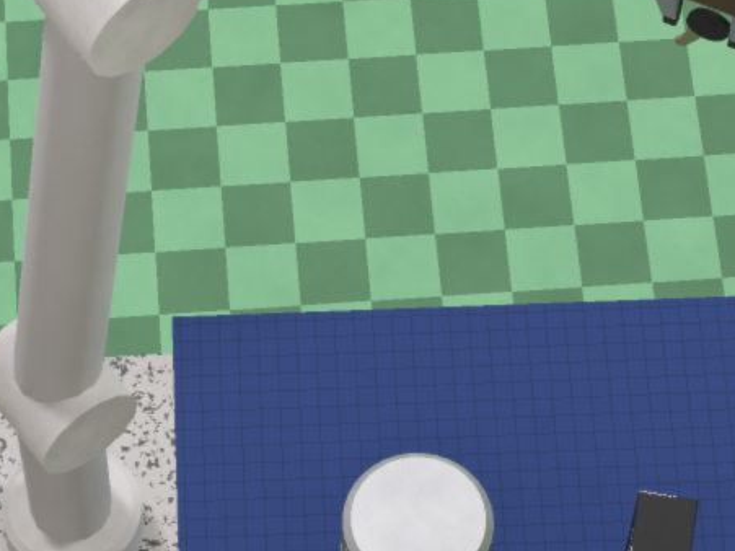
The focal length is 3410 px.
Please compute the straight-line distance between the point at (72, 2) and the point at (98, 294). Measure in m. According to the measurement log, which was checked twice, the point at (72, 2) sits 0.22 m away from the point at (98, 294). 0.22 m
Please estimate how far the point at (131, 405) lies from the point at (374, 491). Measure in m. 0.13 m
